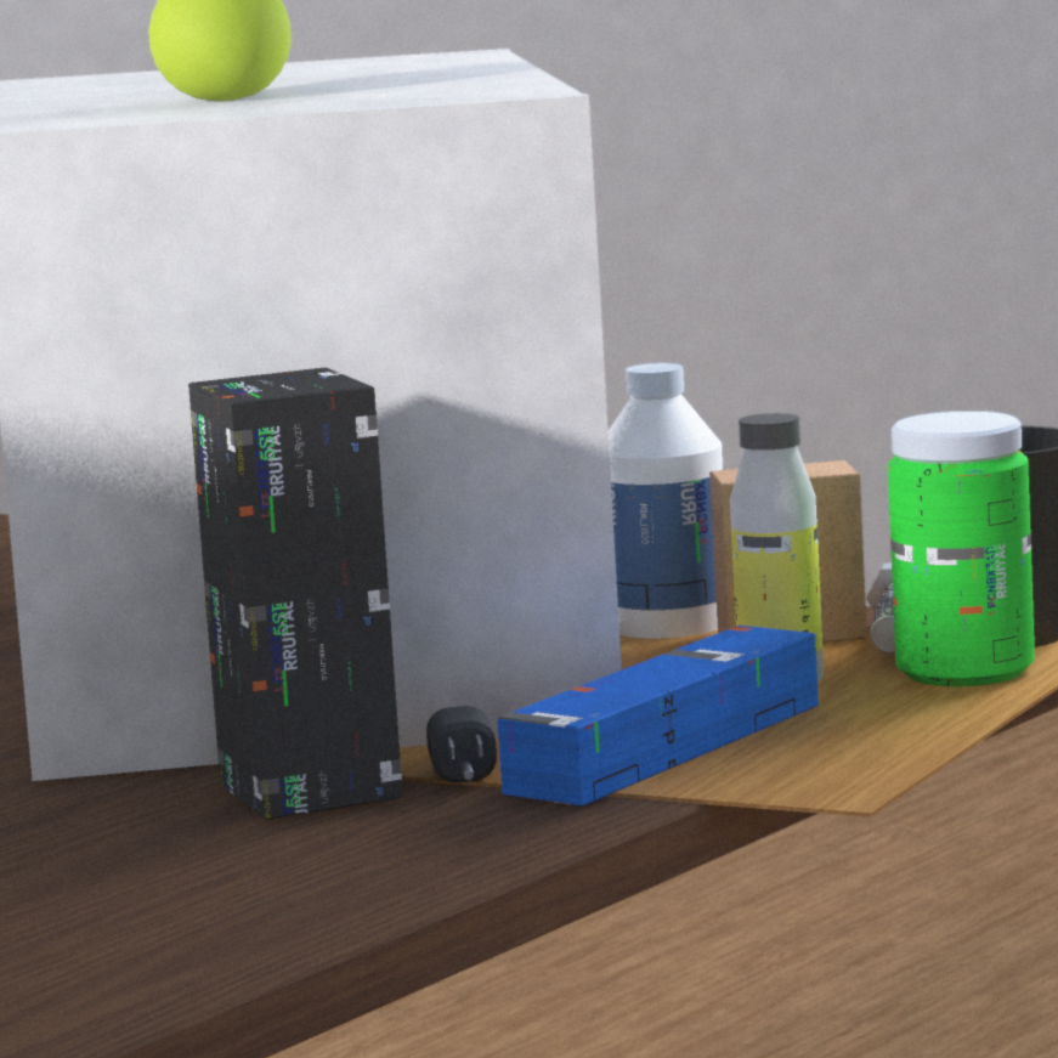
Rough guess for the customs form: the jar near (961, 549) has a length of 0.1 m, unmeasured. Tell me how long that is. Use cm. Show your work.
Depth: about 188.4 cm
Edges: (956, 412), (965, 685)
Apparent span = sqrt((965 - 956)^2 + (685 - 412)^2) = 273 px
Focal length: about 3850 px
Actual span = depth * apparent span / focal length = 188.4 * 273 / 3850 = 13.4 cm
